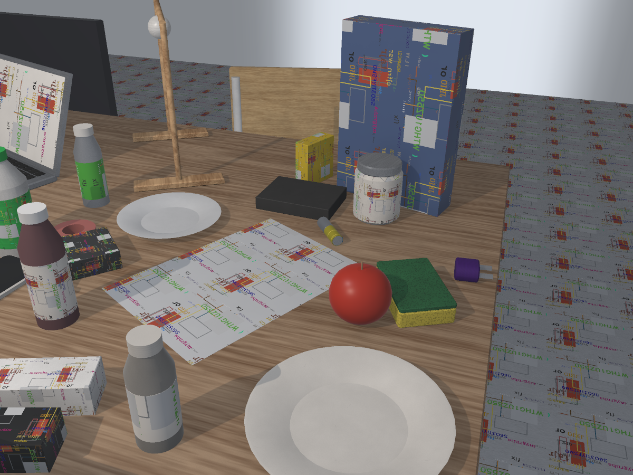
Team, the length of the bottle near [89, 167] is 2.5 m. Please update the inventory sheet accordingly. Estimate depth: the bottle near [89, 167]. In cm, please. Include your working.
2.5 m can't be right, so I'll go by the picture.
True span ≈ 14.0 cm
Edges: (82, 123), (97, 207)
Span in the image = √((97 - 82)² + (207 - 123)²) = 85 px
Focal length ≈ 590 px
Depth = focal length × true span / span in the image = 590 × 14.0 / 85 = 97.2 cm
